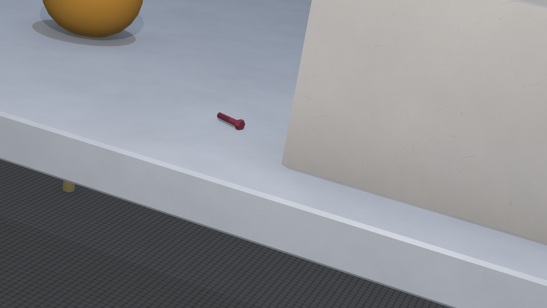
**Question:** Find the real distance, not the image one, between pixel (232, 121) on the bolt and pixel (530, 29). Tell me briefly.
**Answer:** Straight line: 20.1 cm.

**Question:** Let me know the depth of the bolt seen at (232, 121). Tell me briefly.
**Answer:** Estimated at 55.2 cm.

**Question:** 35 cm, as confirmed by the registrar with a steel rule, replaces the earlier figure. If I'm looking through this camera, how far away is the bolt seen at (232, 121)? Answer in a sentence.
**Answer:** It's 35 cm.

